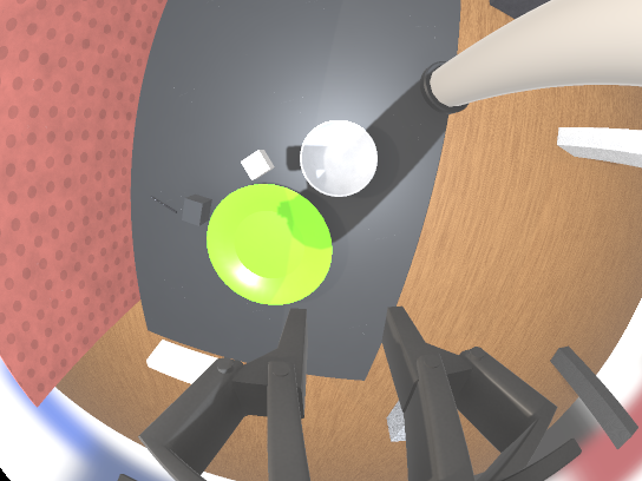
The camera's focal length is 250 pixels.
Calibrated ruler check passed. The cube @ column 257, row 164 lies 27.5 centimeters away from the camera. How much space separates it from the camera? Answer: 27.5 centimeters
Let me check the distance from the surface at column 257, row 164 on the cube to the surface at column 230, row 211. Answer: 7.6 centimeters
